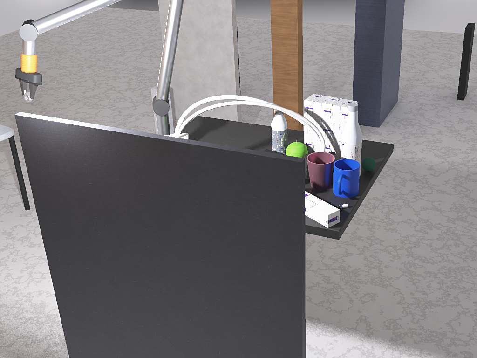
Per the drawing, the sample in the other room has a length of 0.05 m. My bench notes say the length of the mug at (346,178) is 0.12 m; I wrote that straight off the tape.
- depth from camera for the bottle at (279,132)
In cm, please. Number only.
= 220
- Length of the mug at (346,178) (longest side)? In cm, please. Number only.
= 12
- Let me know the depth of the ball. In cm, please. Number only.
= 210
